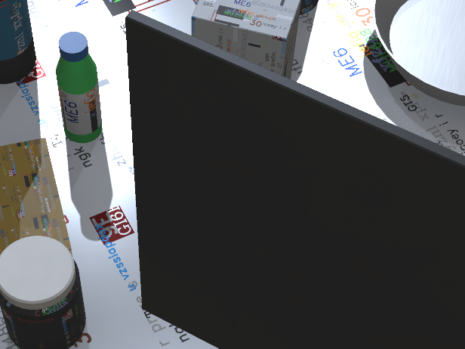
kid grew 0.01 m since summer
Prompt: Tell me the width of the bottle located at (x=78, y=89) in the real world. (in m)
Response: Probably around 0.044 m.

